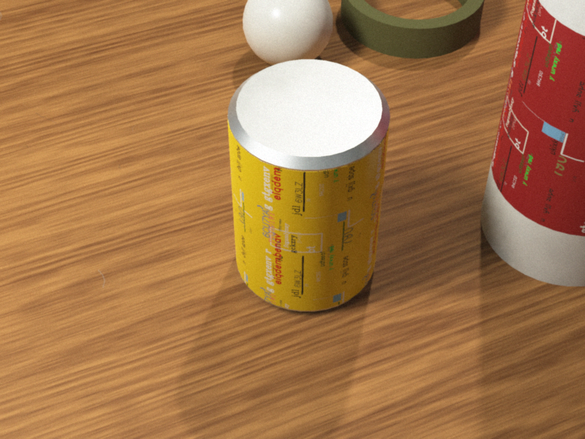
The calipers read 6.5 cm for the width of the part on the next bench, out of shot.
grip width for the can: 7.1 cm
